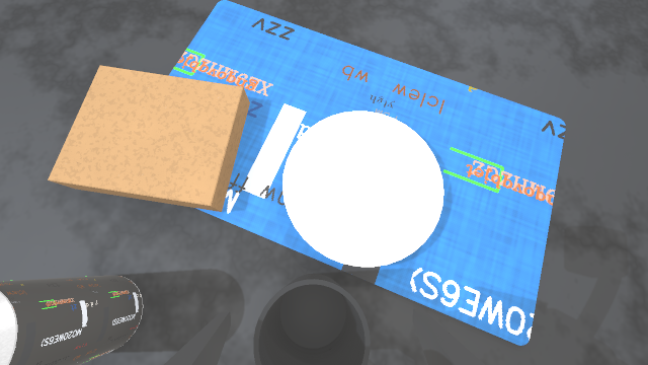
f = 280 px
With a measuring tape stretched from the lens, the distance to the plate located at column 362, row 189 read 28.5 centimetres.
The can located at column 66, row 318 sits 17.4 centimetres from the camera.
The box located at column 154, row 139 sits 26.4 centimetres from the camera.
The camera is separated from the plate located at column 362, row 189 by 28.5 centimetres.
